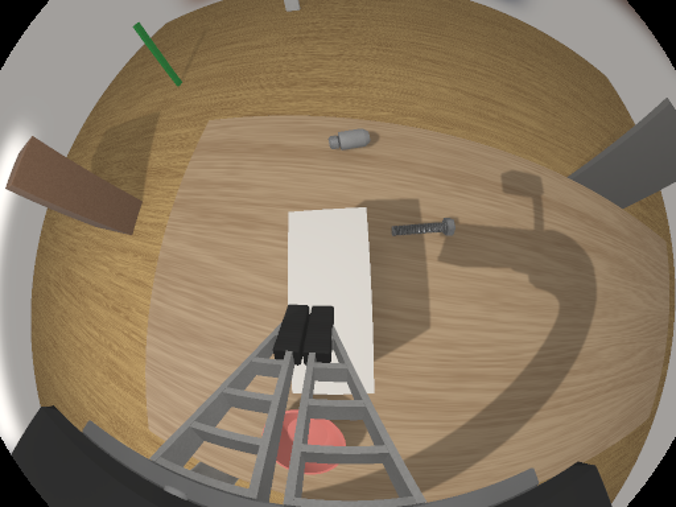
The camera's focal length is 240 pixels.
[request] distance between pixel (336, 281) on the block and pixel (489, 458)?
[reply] That's roughly 34.2 cm.
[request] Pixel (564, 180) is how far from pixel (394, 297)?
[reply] Straight line: 37.5 cm.
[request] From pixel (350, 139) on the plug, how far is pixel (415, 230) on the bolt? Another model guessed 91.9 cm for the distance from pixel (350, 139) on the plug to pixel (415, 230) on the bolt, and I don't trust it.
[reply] Straight line: 13.7 cm.
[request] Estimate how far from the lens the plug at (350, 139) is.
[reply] Its depth is about 27.4 cm.
